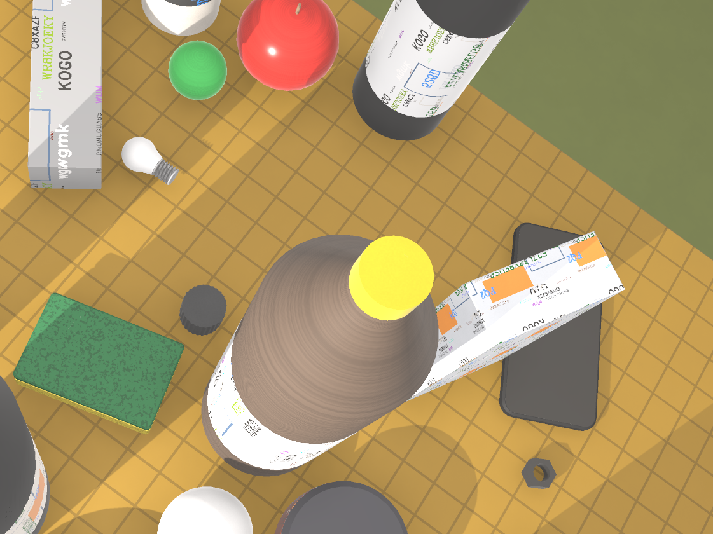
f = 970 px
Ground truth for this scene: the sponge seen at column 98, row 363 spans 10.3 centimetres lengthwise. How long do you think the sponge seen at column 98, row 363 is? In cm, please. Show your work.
Physical size = 10.3 cm (given)
There's nothing to calculate: the length is 10.3 cm.
